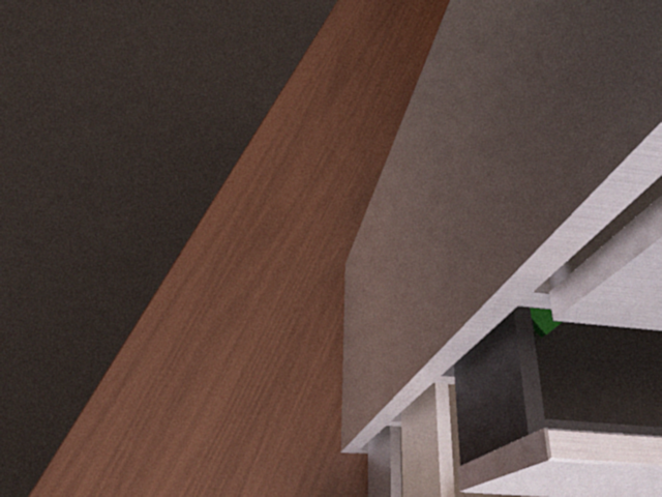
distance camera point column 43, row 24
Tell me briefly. Roughly 175.1cm from the viewpoint.
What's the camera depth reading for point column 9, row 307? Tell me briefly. About 136cm from the camera.
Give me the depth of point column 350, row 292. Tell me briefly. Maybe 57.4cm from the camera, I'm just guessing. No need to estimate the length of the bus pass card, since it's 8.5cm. Roughly 60.2cm from the viewpoint.
